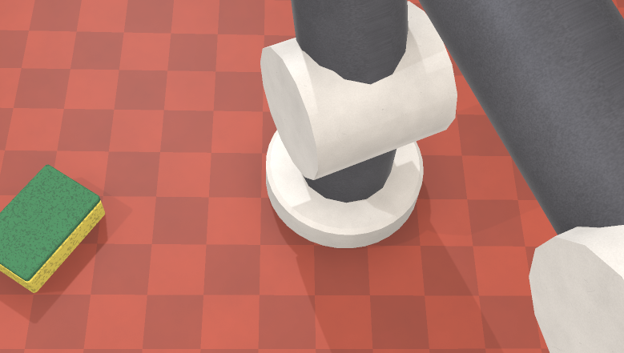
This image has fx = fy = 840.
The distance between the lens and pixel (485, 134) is 82.3 cm.
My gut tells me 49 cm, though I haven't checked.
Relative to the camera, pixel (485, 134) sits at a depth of 82.3 cm.
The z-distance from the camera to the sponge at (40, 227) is 71.6 cm.
